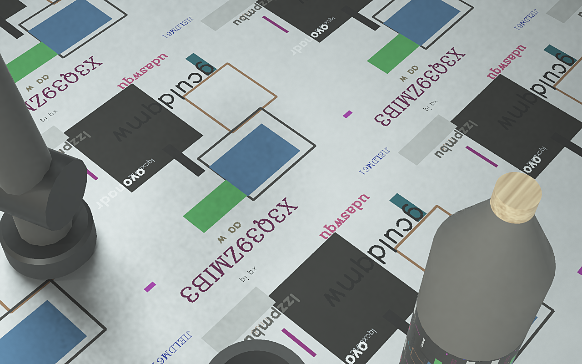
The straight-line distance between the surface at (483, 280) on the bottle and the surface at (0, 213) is 539 mm.
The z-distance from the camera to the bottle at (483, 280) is 618 mm.
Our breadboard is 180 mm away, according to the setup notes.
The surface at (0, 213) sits 943 mm from the camera.
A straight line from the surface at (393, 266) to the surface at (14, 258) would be 369 mm long.
